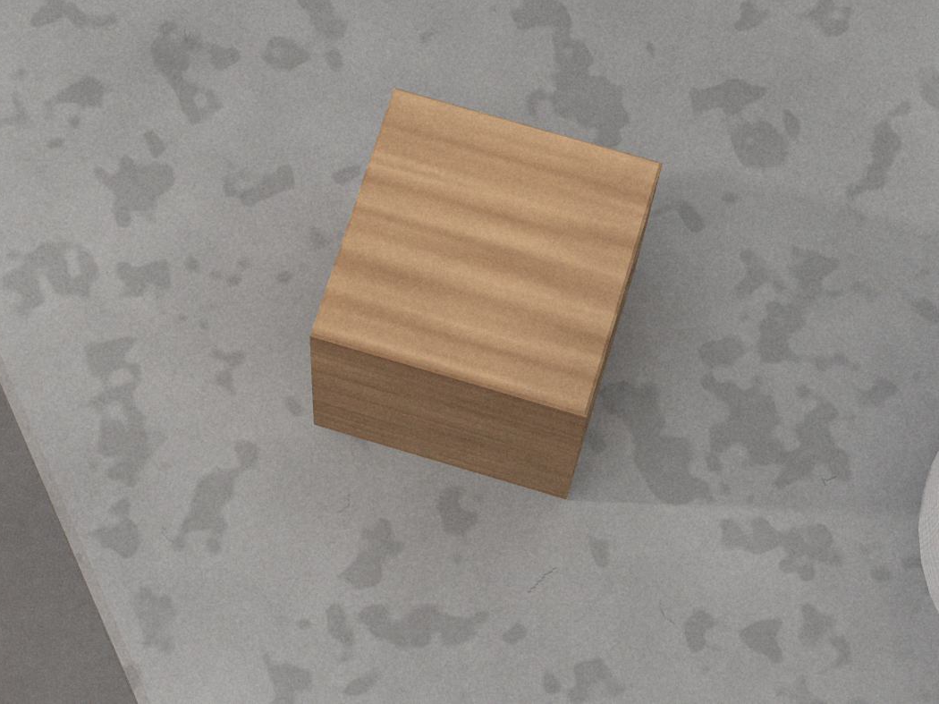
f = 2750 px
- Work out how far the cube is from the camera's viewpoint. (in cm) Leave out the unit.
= 44.8
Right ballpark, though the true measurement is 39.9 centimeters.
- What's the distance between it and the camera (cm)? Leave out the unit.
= 39.9
